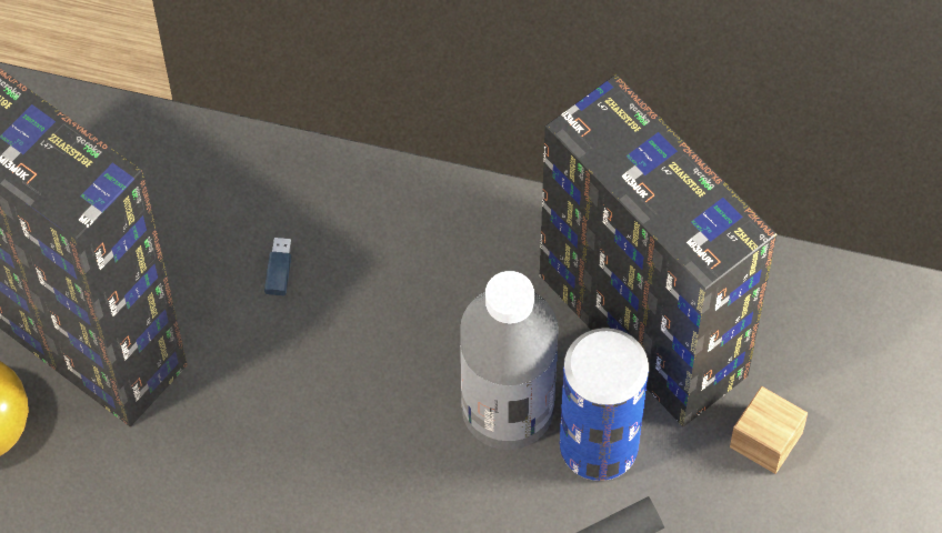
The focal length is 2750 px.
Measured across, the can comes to 0.05 meters.
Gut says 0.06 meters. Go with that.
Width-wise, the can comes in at 0.05 meters.
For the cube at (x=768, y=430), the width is 0.04 meters.
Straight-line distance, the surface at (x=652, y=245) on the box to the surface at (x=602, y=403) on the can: 0.11 meters.
